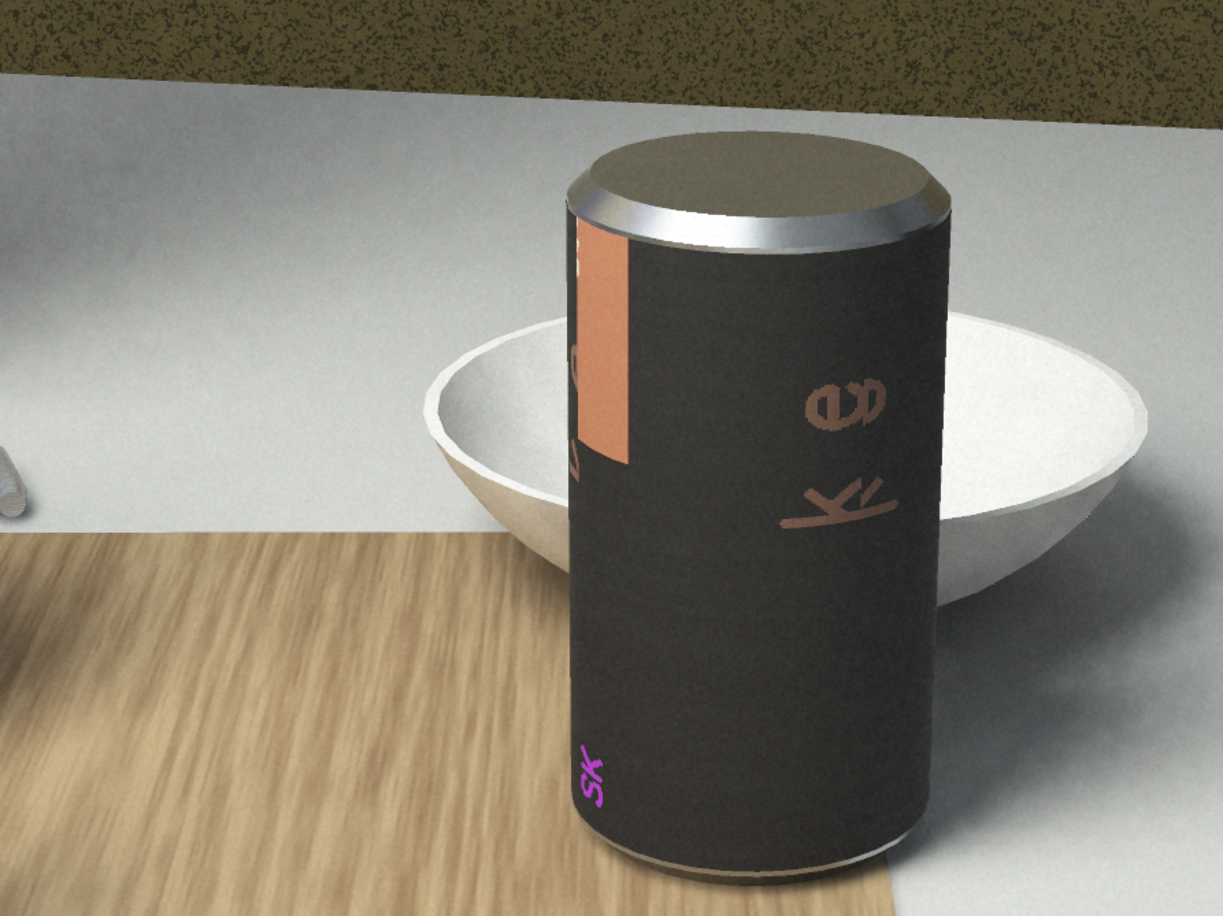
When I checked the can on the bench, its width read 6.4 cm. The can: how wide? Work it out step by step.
Actual size ≈ 6.4 cm, as given
So the width is 6.4 cm.
